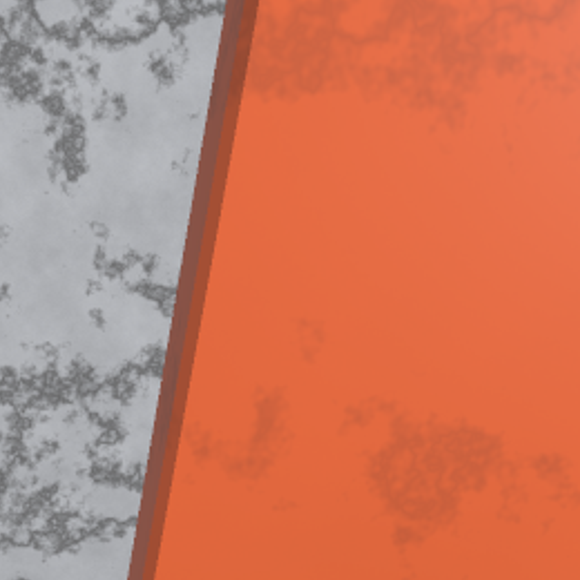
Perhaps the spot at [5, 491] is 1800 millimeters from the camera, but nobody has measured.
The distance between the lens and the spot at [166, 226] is 852 millimeters.
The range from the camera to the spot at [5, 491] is 861 millimeters.
